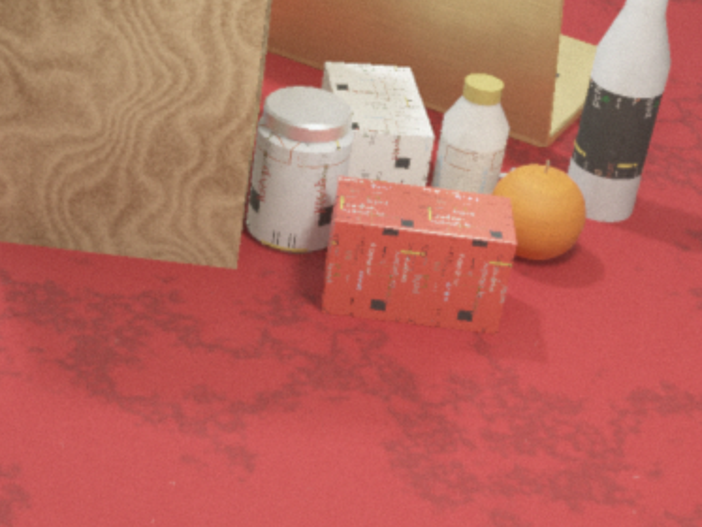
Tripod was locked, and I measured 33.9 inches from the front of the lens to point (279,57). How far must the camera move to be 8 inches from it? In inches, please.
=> 25.9 inches
